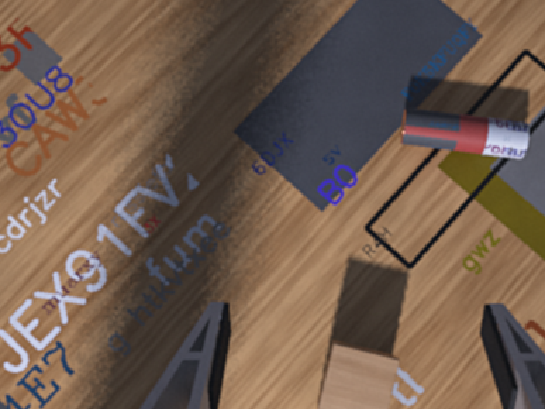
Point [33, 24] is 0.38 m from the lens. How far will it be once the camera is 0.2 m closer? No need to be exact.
0.18 m
